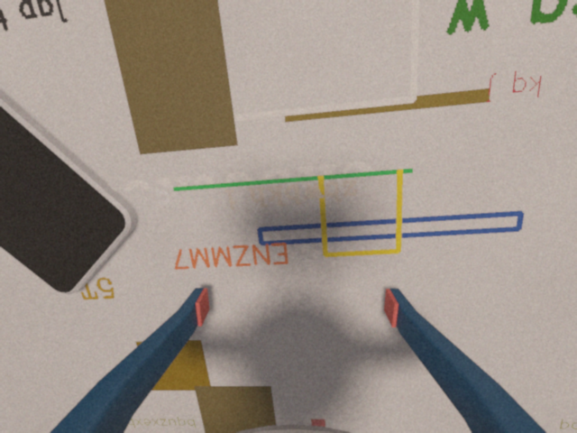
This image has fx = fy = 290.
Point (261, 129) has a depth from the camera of 141 mm.
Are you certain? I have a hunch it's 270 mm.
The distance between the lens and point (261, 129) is 141 mm.
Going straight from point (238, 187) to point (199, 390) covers 144 mm.
